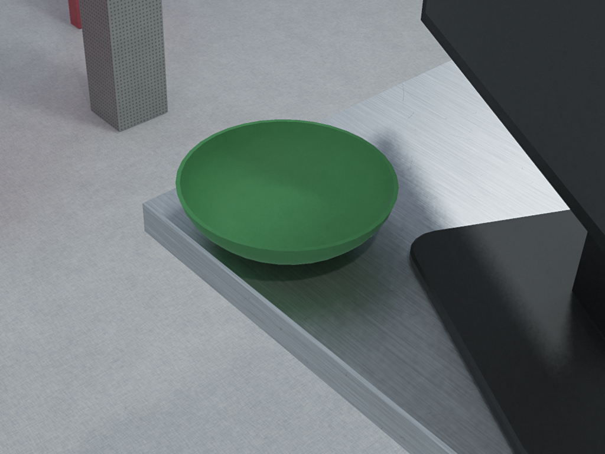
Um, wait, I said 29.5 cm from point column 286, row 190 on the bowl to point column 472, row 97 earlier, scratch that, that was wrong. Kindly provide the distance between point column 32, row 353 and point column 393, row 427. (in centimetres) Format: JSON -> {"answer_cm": 116.8}
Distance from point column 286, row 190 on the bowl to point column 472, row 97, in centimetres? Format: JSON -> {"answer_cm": 21.6}
